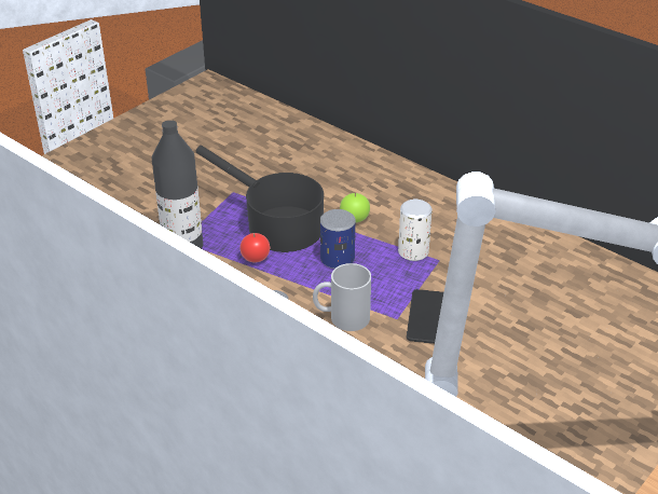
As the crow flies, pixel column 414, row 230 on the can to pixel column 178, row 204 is 0.49 m.
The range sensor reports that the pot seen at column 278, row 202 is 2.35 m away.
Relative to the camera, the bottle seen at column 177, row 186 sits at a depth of 2.1 m.
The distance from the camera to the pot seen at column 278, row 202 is 2.35 m.
